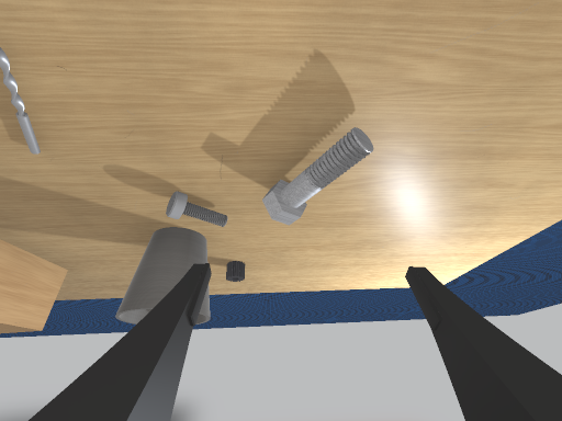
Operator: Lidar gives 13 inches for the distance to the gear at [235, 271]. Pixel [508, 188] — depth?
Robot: 9.1 inches
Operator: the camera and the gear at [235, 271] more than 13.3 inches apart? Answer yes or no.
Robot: no
